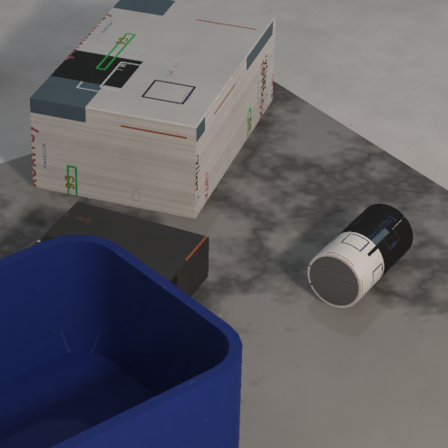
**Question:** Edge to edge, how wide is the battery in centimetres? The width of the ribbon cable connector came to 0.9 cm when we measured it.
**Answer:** 3.2 cm.

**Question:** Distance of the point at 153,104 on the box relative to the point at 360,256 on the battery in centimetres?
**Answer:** 15.8 cm.

